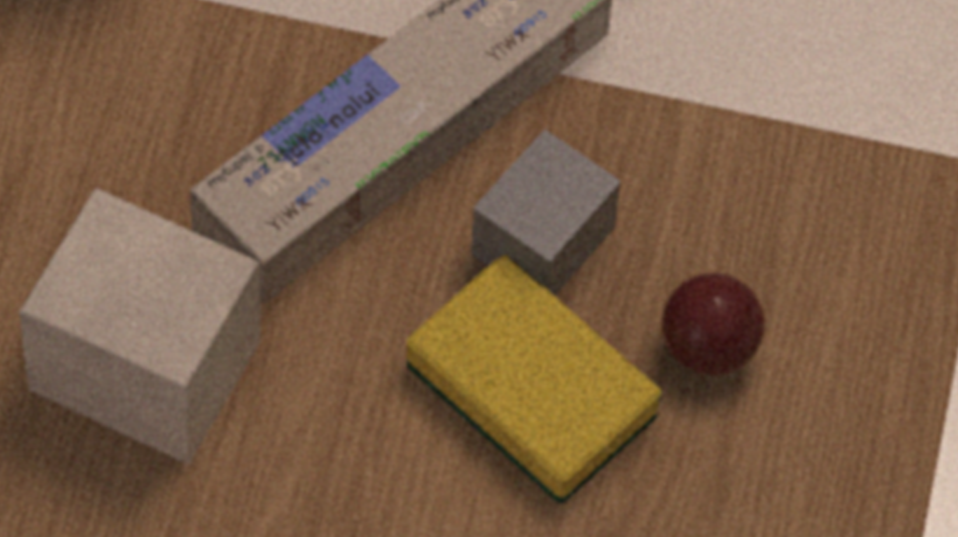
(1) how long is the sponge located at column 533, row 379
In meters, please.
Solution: Roughly 0.09m.
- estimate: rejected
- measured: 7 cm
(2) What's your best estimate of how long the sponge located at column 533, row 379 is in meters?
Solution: 0.07m.
